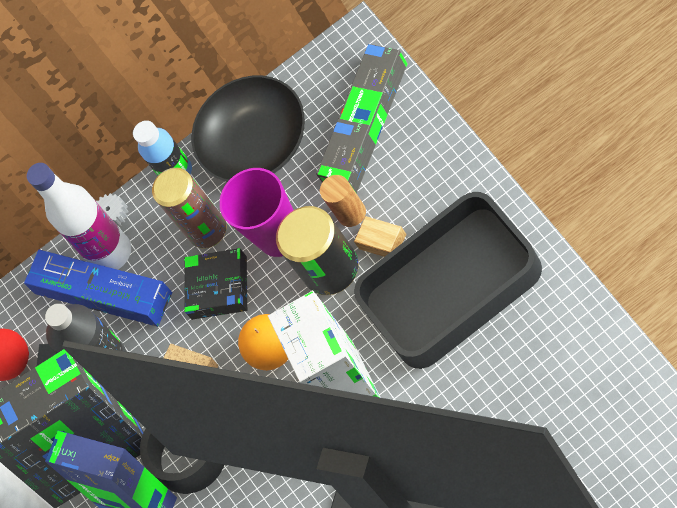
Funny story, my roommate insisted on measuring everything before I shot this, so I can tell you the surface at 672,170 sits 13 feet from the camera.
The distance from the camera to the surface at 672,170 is 13 feet.
